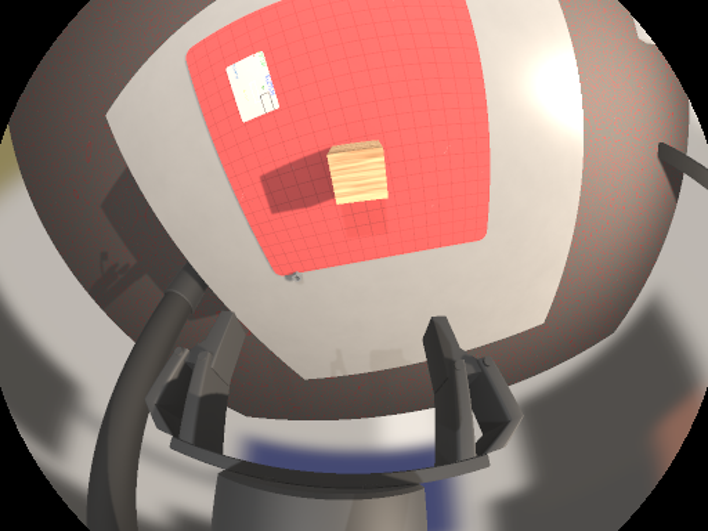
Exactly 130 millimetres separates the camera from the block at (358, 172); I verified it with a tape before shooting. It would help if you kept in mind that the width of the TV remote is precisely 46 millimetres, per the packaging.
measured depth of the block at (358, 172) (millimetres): 130
